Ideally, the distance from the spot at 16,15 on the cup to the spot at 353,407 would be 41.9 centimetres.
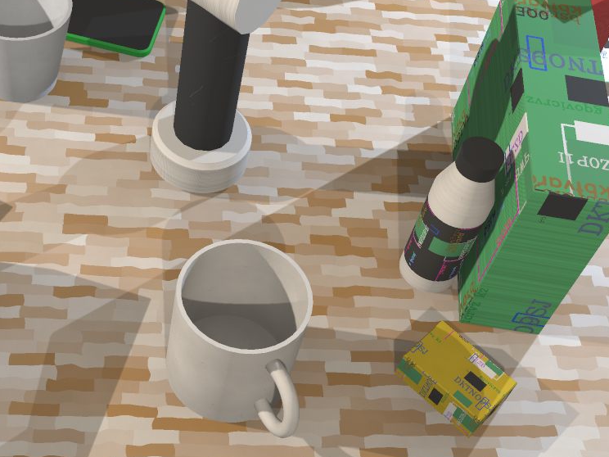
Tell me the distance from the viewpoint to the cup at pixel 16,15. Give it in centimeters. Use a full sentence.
The z-distance from the camera to the cup at pixel 16,15 is 82.6 centimetres.
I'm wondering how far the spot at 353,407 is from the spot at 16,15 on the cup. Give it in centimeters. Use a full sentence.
In the real scene, the spot at 16,15 on the cup and the spot at 353,407 are separated by 42.1 centimetres, point to point.
